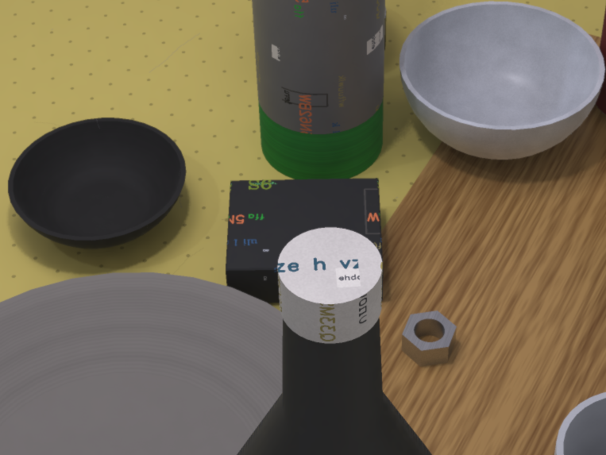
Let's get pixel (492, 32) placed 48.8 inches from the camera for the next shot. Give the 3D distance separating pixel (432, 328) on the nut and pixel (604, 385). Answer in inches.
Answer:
3.7 inches.
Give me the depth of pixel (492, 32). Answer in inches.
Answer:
36.2 inches.
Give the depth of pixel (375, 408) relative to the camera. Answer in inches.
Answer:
17.6 inches.
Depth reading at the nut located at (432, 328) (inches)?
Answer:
30.8 inches.
